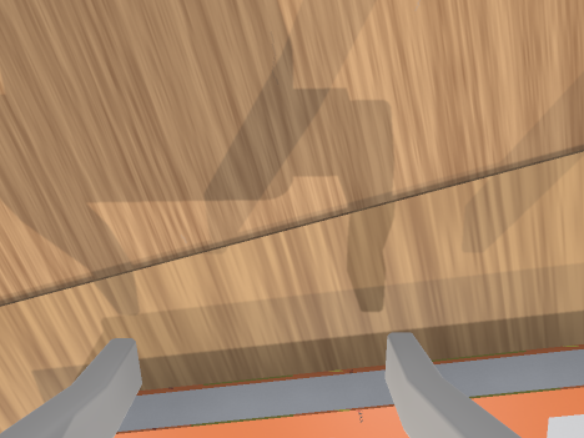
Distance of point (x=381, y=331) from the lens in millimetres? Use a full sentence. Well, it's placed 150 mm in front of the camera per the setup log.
Along the camera's viewing axis, point (x=381, y=331) is 150 mm out.
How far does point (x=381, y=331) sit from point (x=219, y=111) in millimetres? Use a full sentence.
As the crow flies, point (x=219, y=111) to point (x=381, y=331) is 101 mm.
